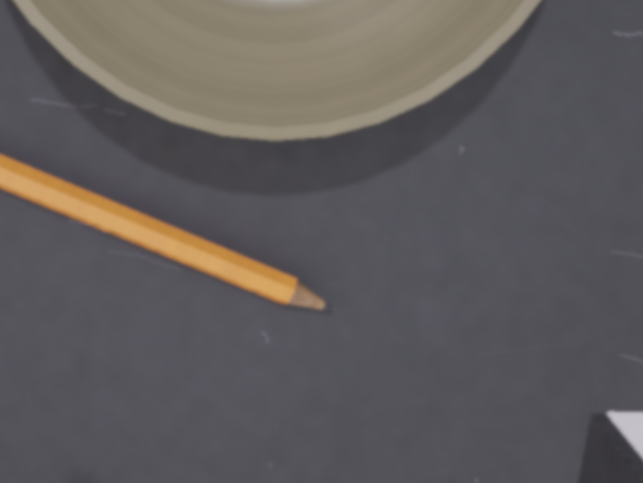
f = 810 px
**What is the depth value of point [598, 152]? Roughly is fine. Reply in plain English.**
Roughly 24 cm from the viewpoint.

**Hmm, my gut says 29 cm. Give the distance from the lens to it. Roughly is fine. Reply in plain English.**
Roughly 24 cm from the viewpoint.

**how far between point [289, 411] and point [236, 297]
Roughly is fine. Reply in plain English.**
I'd say 4 cm.

